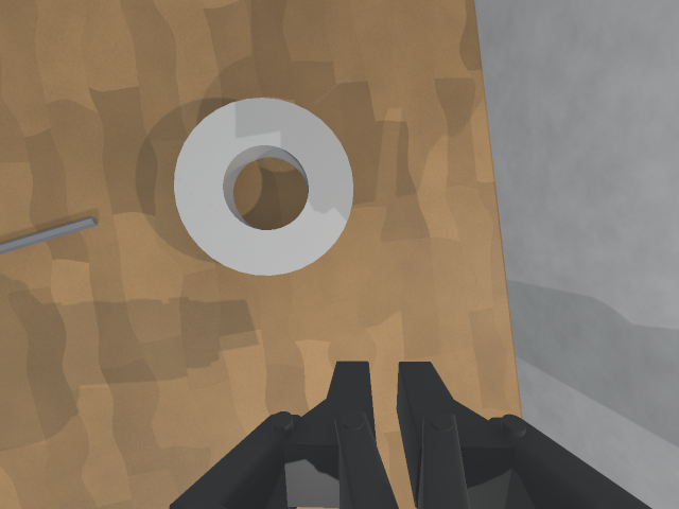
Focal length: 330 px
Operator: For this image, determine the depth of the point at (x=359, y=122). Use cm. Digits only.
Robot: 14.7
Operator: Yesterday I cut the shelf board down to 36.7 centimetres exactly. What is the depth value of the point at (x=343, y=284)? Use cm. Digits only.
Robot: 15
